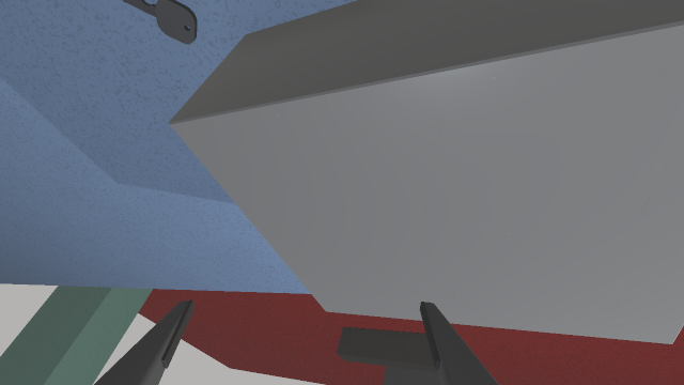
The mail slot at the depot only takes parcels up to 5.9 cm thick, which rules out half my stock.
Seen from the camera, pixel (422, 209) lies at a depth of 17.3 cm.
